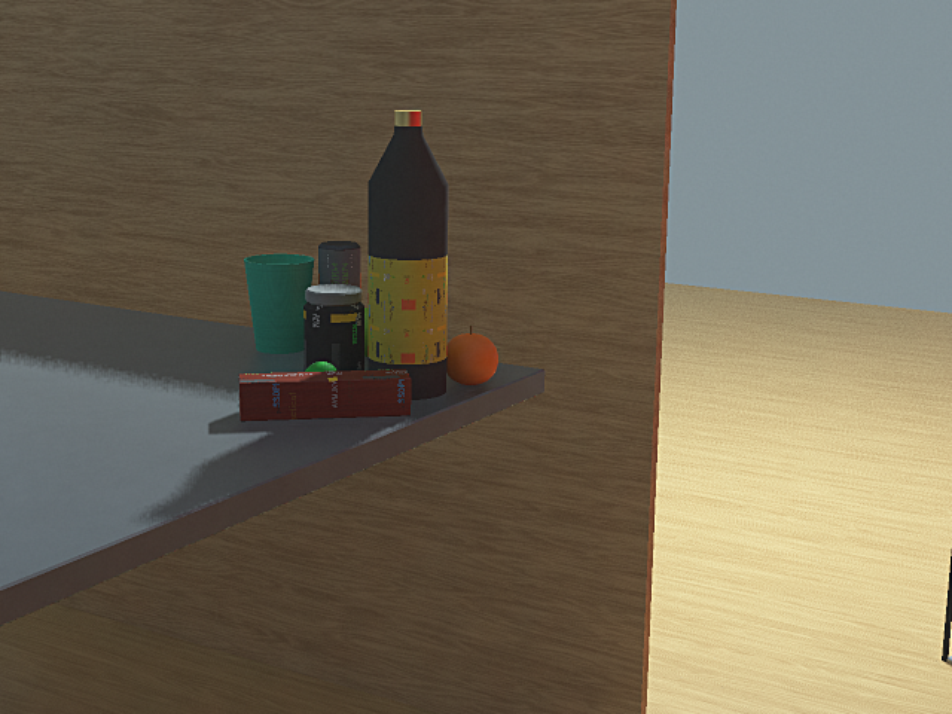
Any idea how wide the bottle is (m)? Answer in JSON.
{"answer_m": 0.09}

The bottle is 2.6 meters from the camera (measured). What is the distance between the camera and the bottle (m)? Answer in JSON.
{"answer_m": 2.6}

